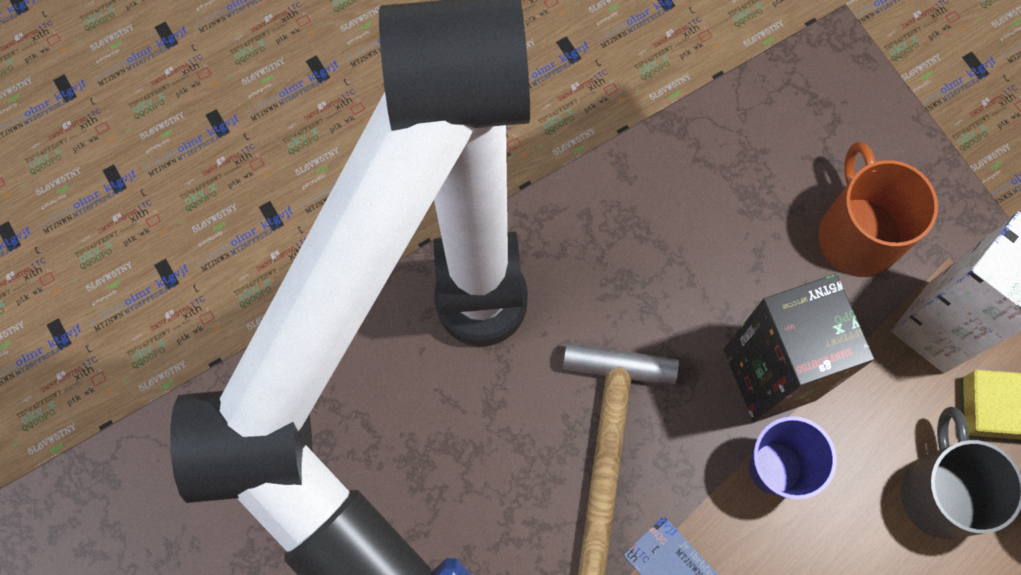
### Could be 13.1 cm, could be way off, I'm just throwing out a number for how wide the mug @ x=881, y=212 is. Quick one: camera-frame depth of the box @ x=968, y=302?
99.7 cm.

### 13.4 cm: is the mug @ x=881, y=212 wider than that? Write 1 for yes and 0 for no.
0

